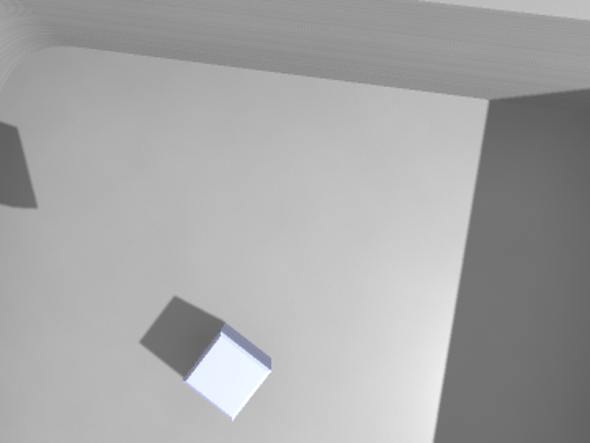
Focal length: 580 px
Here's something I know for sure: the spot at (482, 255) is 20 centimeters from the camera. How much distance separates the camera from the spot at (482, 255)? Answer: Depth: 20 centimeters.
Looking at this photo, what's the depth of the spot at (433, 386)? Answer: It's 19.8 centimeters away.
